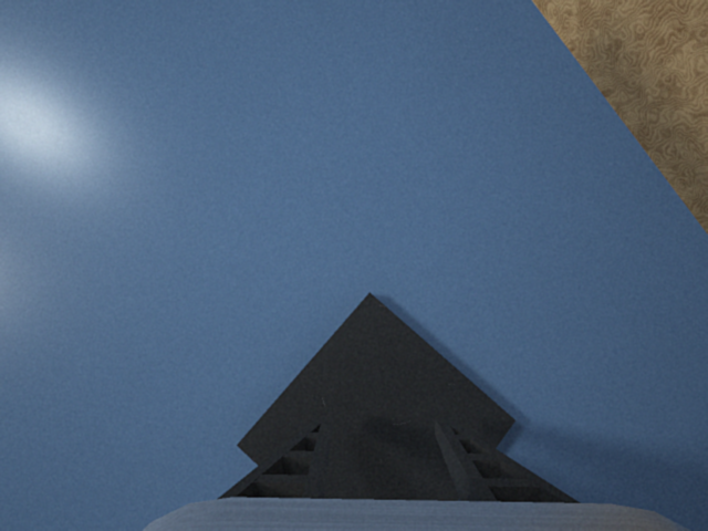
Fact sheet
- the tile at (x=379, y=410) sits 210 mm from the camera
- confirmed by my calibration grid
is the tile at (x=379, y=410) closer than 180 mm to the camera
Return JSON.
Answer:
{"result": false}
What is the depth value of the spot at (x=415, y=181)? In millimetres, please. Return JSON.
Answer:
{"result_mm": 244}
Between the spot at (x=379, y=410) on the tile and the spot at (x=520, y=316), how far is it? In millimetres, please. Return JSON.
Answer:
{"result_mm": 100}
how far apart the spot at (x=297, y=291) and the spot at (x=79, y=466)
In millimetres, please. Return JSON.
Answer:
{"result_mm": 143}
